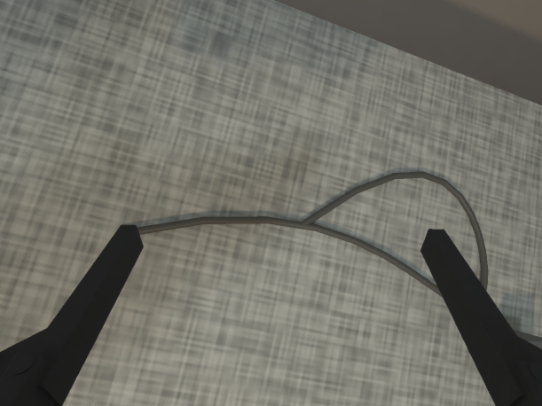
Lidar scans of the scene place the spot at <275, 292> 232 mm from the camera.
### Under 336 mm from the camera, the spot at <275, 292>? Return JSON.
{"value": true}

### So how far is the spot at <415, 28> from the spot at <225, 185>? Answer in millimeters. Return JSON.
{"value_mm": 668}

